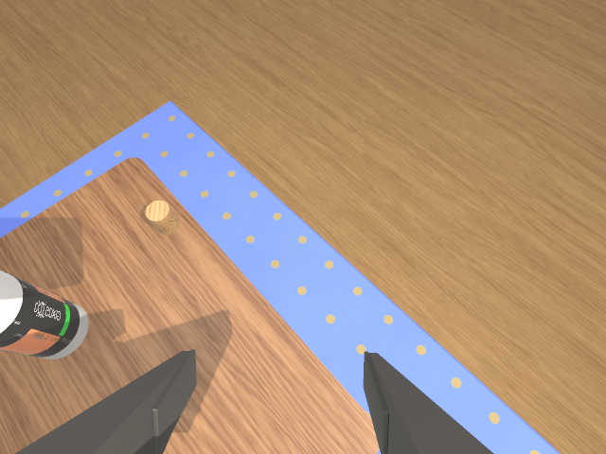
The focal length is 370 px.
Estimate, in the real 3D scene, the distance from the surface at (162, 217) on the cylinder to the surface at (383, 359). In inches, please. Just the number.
10.8
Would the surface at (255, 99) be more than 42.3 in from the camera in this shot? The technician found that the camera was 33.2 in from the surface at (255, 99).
no
